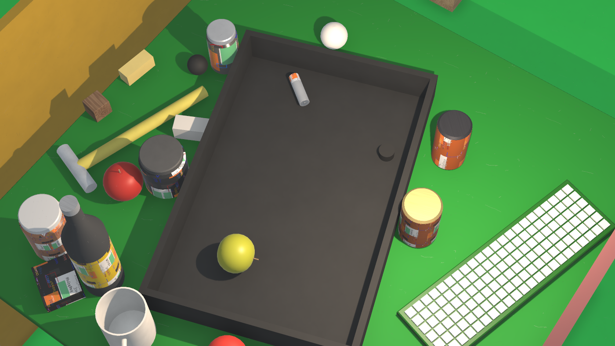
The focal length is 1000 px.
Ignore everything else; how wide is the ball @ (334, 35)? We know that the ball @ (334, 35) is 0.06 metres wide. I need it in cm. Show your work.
Physical span ≈ 6.0 cm (given)
So the width is 6.0 cm.
